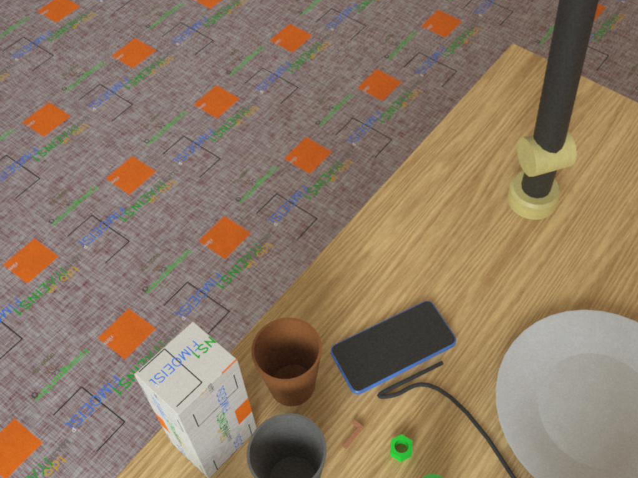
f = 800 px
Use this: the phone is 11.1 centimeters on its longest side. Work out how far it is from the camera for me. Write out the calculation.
Real size = 11.1 cm (given)
Endpoints: (341, 372), (444, 320)
Apparent size = sqrt((444 - 341)^2 + (372 - 320)^2) = 115 px
Depth = focal length * real size / apparent size = 800 * 11.1 / 115 = 77.2 cm
